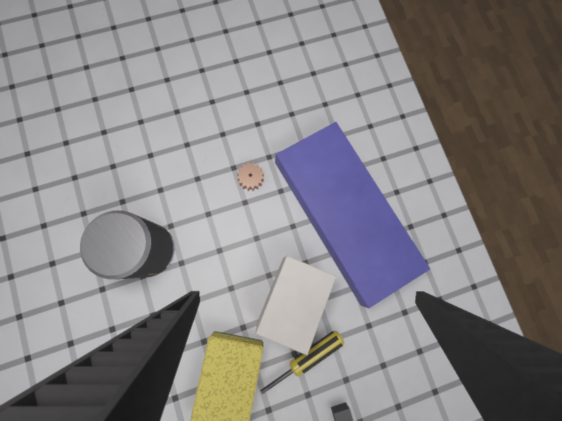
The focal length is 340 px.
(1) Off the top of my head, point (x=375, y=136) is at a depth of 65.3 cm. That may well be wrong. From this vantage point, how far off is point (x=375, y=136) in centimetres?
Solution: 51.1 cm
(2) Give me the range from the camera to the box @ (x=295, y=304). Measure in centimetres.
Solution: 38.3 cm
